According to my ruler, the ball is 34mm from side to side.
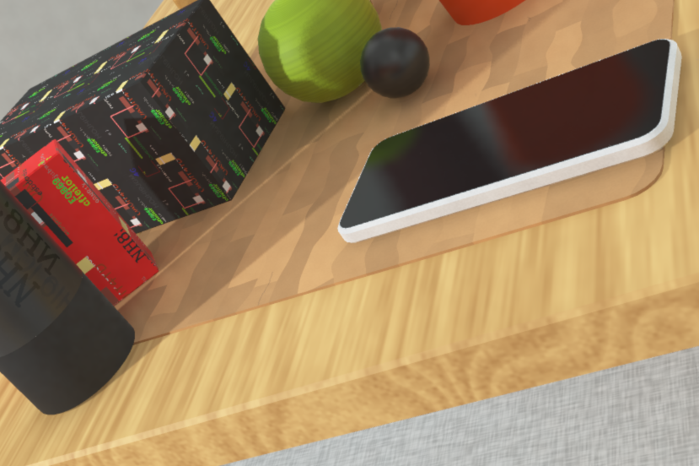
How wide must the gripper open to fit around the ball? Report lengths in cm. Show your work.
Physical size = 3.4 cm (your figure)
There's nothing to calculate: the width is 3.4 cm.
